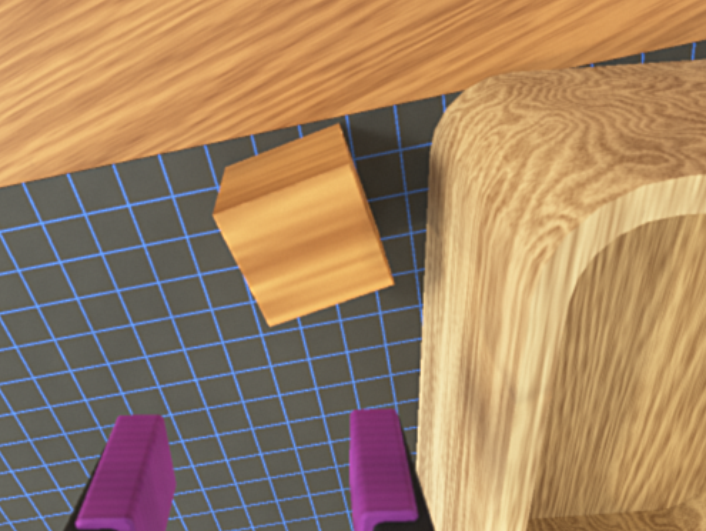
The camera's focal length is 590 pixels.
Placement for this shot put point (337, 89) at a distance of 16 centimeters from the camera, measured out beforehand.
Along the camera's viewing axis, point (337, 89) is 16 centimeters out.
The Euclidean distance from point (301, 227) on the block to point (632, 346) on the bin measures 13 centimeters.
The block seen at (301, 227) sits 14 centimeters from the camera.
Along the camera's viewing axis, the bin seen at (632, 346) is 21 centimeters out.
